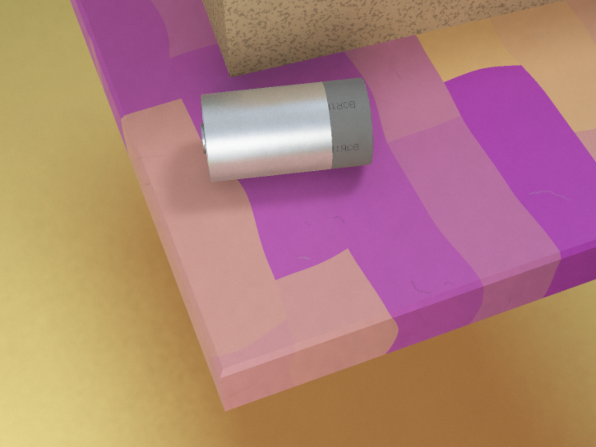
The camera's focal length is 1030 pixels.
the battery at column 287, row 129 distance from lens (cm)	37.2
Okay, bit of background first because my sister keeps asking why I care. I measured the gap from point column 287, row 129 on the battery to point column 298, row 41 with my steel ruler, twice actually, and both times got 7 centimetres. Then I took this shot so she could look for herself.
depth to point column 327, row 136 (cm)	40.5
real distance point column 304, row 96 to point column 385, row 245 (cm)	6.7
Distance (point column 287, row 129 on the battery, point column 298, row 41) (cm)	7
